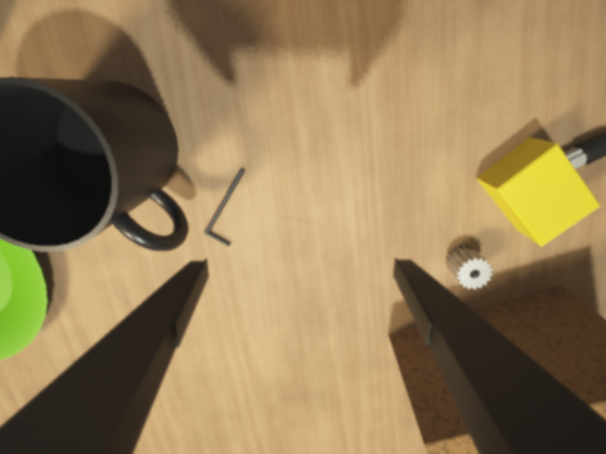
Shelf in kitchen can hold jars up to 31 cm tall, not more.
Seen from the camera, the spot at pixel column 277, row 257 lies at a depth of 28.3 cm.
